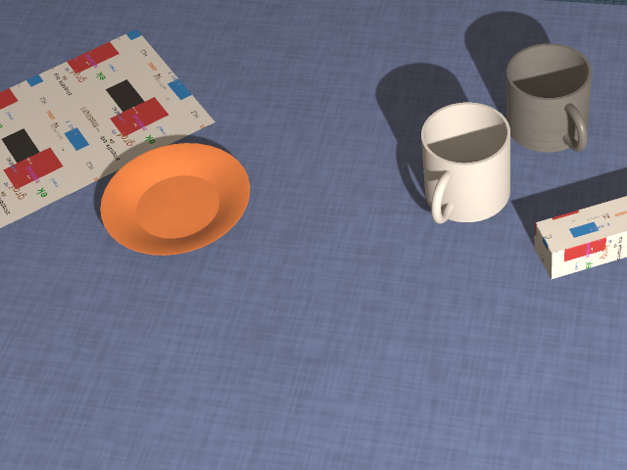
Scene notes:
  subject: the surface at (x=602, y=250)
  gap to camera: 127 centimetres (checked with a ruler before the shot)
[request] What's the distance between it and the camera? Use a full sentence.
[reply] Along the camera's viewing axis, the surface at (x=602, y=250) is 127 centimetres out.
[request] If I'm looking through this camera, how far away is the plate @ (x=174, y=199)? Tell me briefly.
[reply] The camera depth at the plate @ (x=174, y=199) is 141 centimetres.
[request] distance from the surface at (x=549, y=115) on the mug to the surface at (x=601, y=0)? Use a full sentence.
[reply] Measured point to point, the surface at (x=549, y=115) on the mug and the surface at (x=601, y=0) are 141 centimetres apart.
